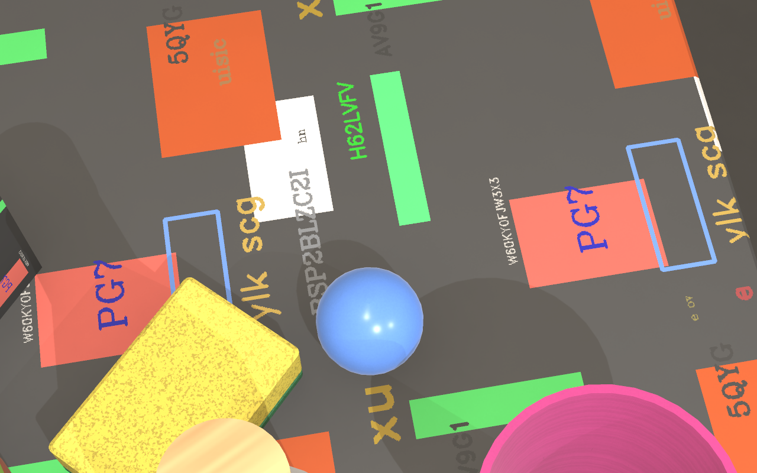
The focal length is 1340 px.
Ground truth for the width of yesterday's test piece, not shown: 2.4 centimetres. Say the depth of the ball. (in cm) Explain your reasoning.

Real size ≈ 4.2 cm
Endpoints: (316, 321), (423, 321)
Apparent size = 423 - 316 = 107 px
Depth = focal length · real size / apparent size = 1340 · 4.2 / 107 = 52.6 cm
